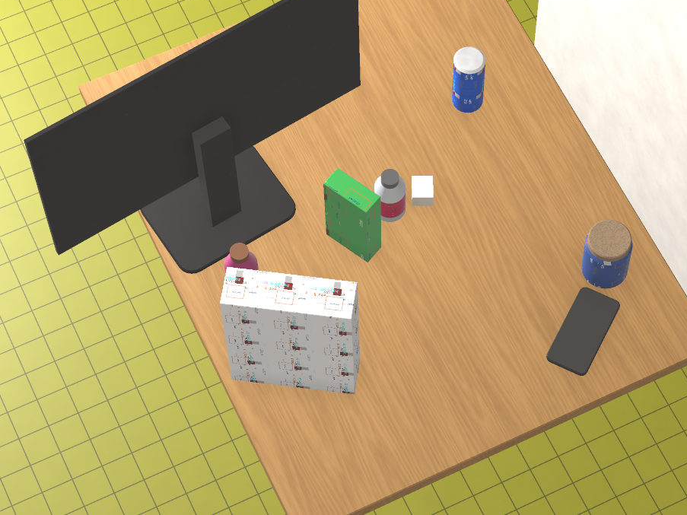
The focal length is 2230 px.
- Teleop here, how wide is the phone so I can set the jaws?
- About 0.07 metres.
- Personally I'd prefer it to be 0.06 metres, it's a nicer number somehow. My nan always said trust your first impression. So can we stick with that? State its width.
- About 0.07 metres.
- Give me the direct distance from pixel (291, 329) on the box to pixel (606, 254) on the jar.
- About 0.53 metres.
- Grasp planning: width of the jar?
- About 0.08 metres.
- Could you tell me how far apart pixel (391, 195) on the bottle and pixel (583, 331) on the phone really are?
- About 0.38 metres.
